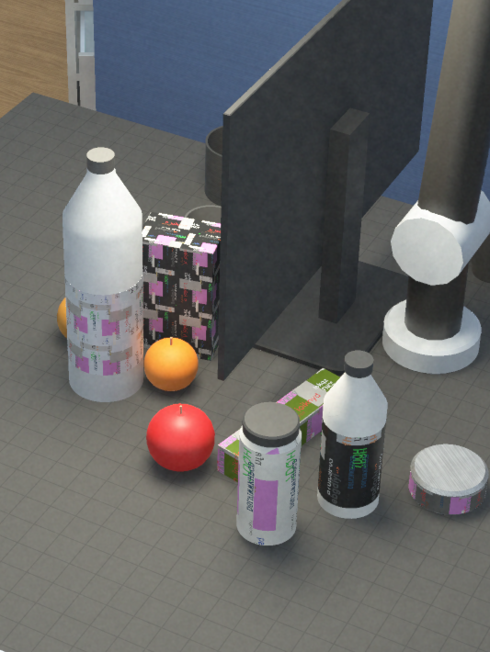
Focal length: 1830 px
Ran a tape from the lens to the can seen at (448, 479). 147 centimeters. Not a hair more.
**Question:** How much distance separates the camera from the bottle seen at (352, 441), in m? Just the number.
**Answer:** 1.42

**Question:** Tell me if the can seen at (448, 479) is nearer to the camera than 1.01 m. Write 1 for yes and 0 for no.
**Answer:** 0

